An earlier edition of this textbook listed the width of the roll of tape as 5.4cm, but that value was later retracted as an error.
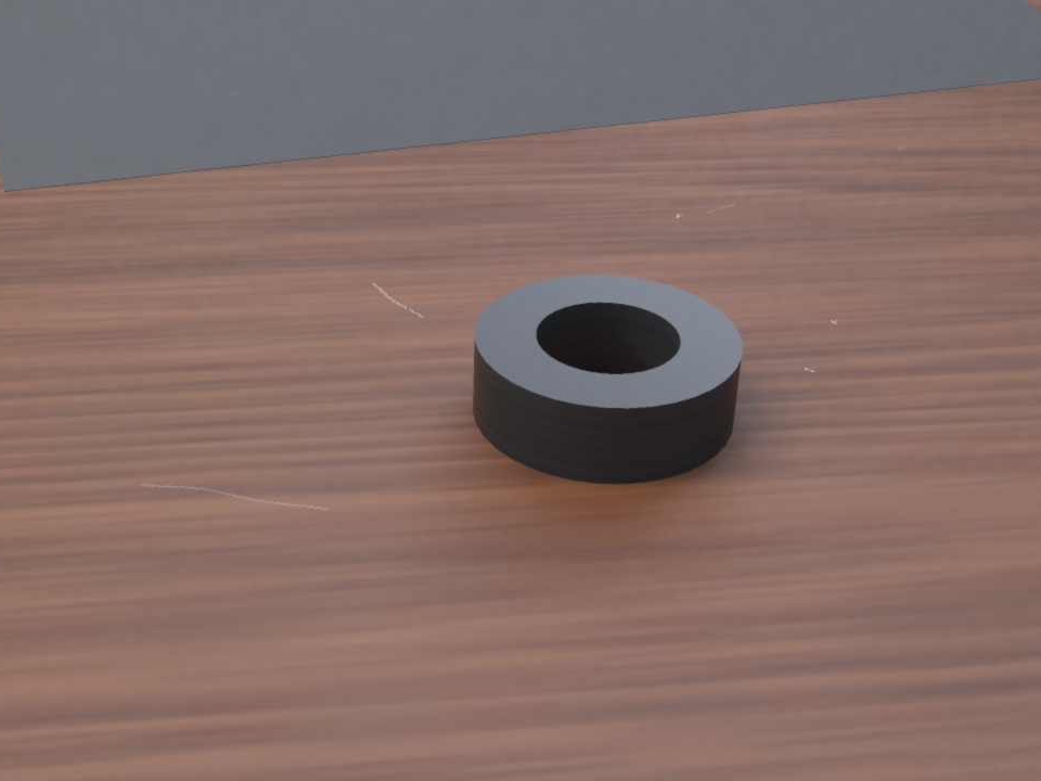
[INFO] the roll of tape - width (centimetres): 5.6
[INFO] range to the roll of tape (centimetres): 34.6
